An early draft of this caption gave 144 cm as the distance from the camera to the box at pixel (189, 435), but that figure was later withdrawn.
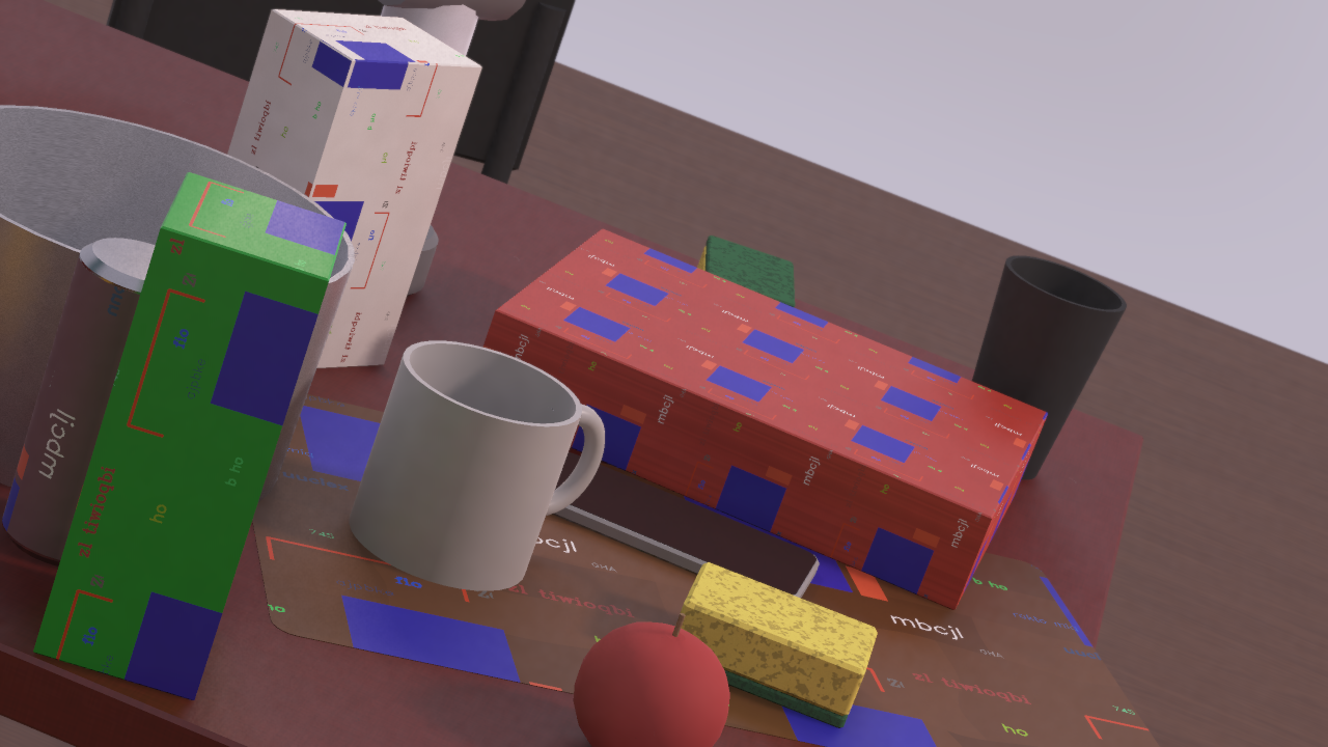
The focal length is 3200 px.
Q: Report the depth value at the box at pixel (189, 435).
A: approximately 124 cm
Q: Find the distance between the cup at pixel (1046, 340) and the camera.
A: approximately 182 cm
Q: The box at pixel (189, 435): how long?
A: approximately 20 cm
